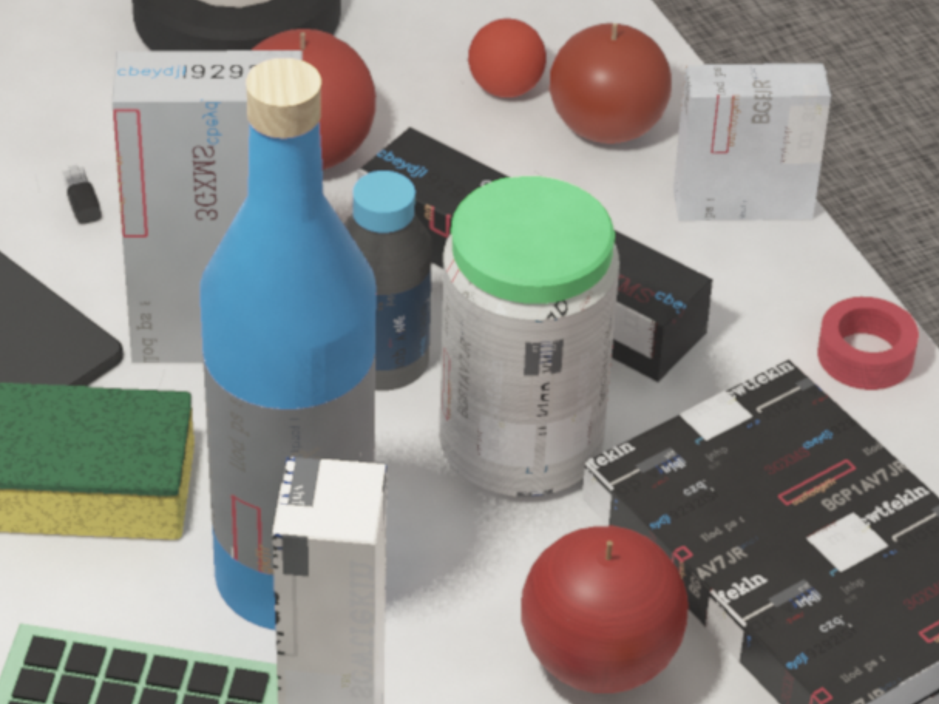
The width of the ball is 0.04m.
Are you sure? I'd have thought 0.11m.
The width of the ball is 0.04m.
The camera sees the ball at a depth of 1.58m.
